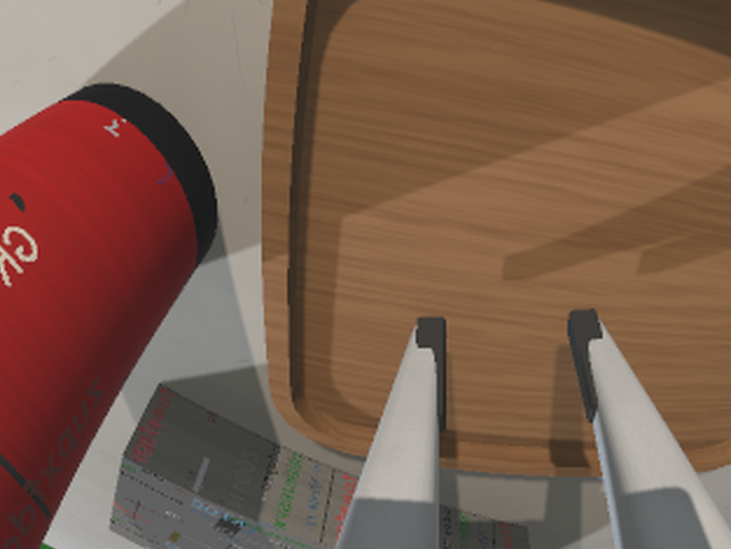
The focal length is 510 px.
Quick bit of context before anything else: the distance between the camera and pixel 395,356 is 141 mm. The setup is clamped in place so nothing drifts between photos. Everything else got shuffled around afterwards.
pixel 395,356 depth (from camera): 141 mm
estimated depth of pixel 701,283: 111 mm
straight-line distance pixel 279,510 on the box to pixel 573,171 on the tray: 147 mm
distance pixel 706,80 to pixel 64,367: 129 mm
